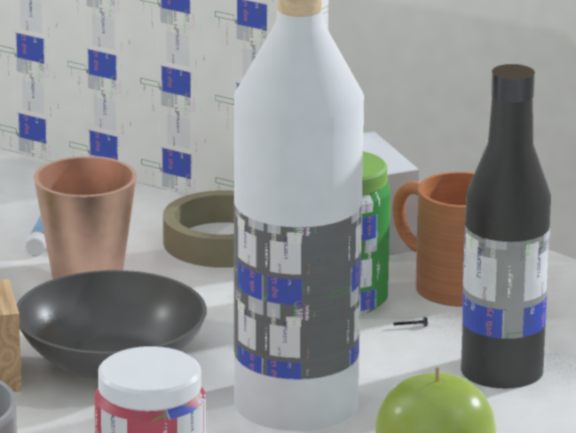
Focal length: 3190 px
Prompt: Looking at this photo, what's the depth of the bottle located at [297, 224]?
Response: 2.2 m.

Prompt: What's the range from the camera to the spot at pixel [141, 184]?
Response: 2.6 m.

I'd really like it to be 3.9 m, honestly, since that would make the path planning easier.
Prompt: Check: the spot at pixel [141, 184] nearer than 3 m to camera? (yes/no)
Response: Yes.

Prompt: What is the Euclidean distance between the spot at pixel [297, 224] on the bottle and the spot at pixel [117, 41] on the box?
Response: 0.5 m.

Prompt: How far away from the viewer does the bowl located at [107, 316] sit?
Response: 2.4 m.

